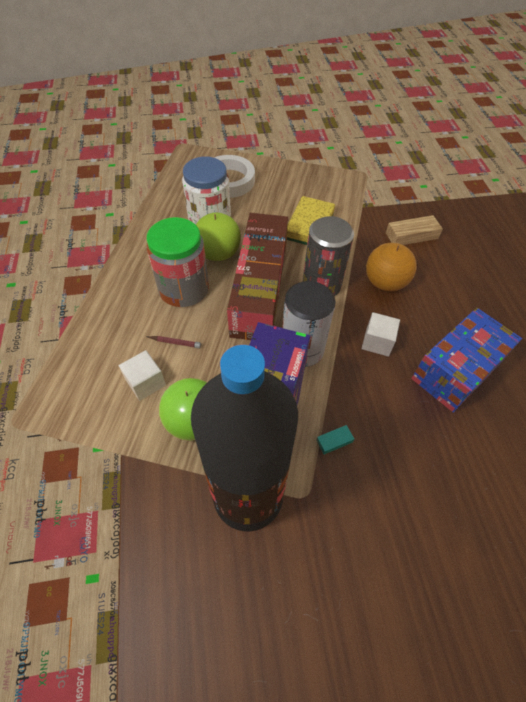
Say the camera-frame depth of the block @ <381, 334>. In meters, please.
About 0.647 metres.
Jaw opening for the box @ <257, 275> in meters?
About 0.067 metres.
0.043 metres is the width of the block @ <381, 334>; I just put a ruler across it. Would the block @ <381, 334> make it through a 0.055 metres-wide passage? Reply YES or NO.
YES.
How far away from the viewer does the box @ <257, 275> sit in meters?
About 0.672 metres.
